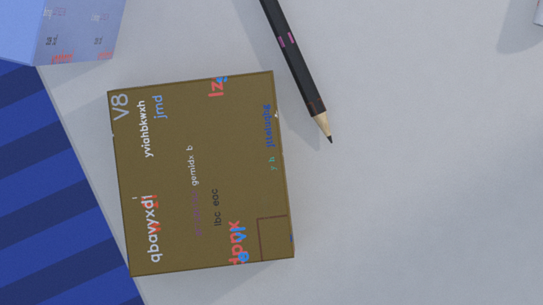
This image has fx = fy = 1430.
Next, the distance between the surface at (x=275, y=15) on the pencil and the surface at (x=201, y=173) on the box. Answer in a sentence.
The Euclidean distance from the surface at (x=275, y=15) on the pencil to the surface at (x=201, y=173) on the box measures 8.2 centimetres.
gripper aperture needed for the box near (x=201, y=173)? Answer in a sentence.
The box near (x=201, y=173) measures 7.6 centimetres across.
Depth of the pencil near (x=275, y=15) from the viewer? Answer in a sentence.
The range from the camera to the pencil near (x=275, y=15) is 66.7 centimetres.
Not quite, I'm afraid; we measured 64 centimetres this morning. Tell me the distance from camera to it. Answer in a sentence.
The camera is separated from the pencil near (x=275, y=15) by 64 centimetres.
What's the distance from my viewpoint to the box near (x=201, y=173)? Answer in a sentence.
The range from the camera to the box near (x=201, y=173) is 62.2 centimetres.
